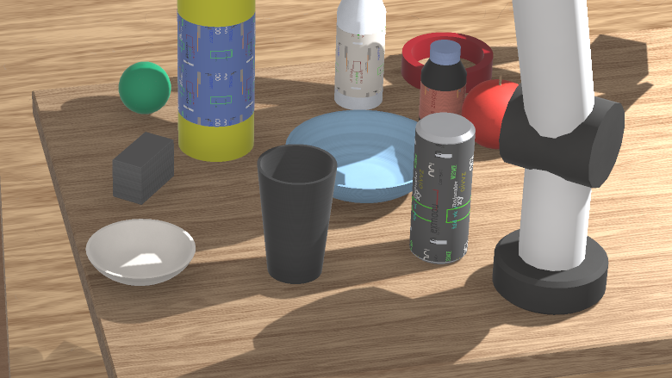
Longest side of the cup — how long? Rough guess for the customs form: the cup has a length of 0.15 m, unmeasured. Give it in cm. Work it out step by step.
Depth ≈ 201.8 cm
Opposite edges: (295, 143), (308, 281)
Span in pixels = √((308 - 295)² + (281 - 143)²) = 139 px
Focal length ≈ 2240 px
Physical span = depth · span in pixels / focal length = 201.8 · 139 / 2240 = 12.5 cm
